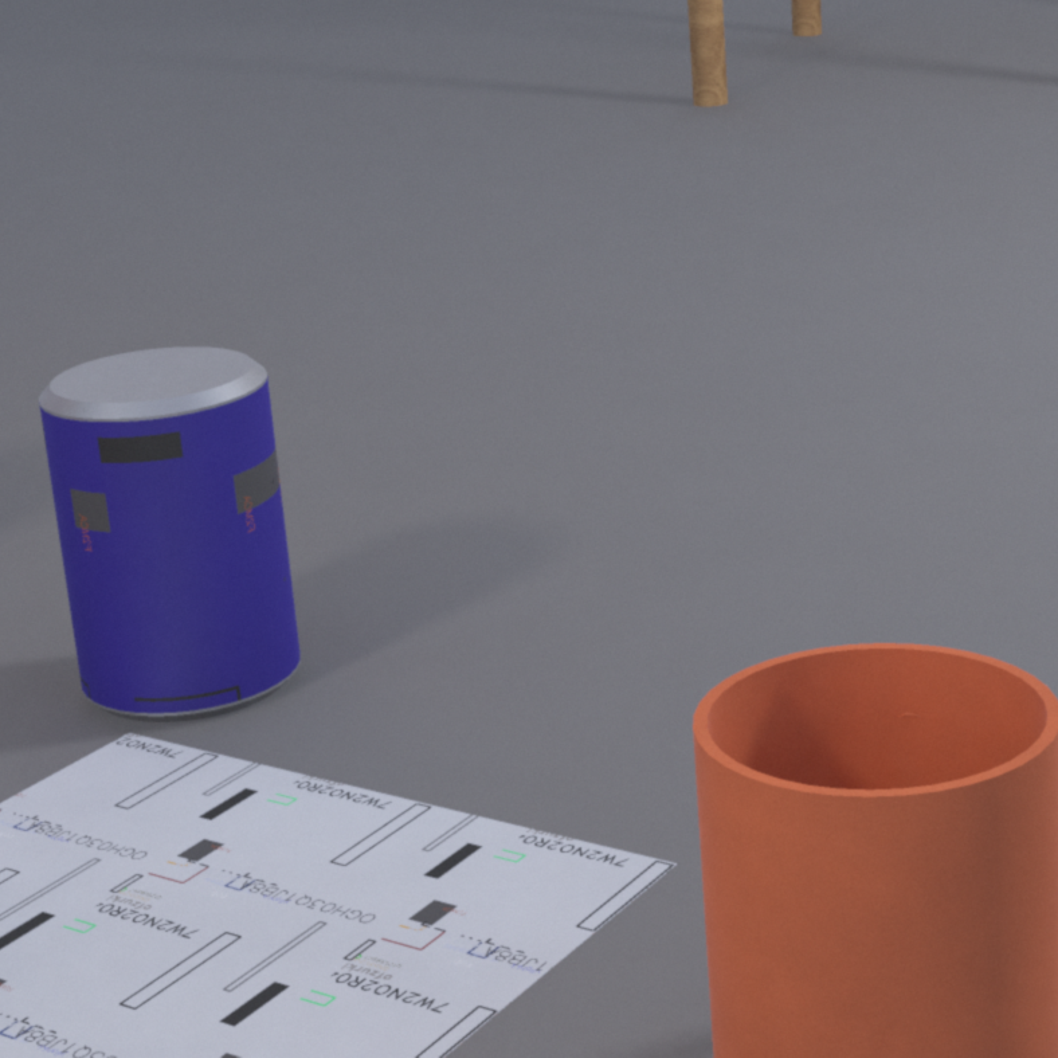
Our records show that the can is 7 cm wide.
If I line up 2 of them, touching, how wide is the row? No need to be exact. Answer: That would be 14 cm.
